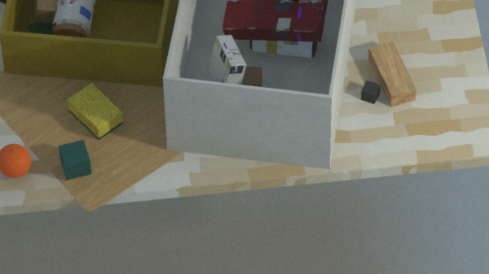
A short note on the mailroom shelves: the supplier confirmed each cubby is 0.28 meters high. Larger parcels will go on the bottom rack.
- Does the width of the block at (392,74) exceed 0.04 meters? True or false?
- true
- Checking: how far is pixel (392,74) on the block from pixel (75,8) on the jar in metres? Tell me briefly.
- Somewhere around 0.6 meters.
